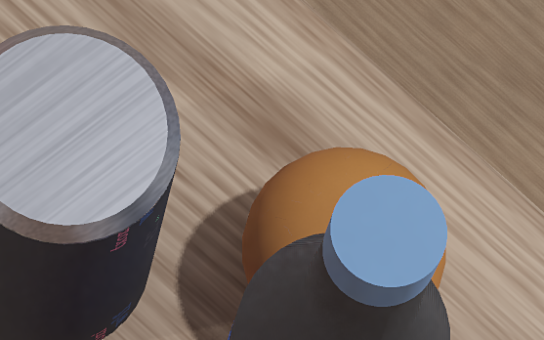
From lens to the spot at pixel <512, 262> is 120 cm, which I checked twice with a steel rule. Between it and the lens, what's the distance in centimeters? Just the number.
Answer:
120
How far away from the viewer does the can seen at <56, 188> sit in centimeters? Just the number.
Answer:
106.4
